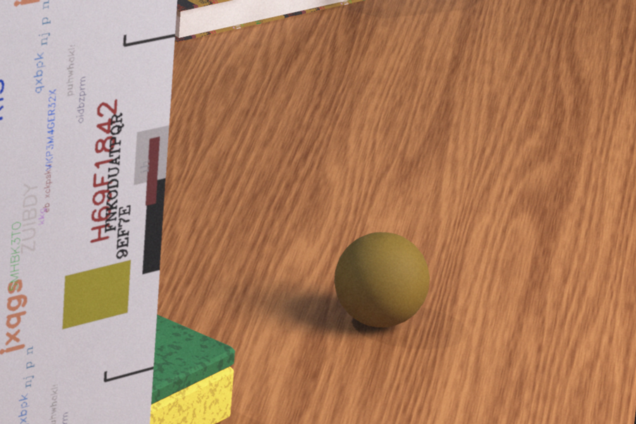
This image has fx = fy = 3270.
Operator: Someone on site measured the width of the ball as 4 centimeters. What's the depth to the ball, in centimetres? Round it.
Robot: 137 centimeters
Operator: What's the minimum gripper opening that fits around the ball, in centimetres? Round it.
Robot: 4 centimeters
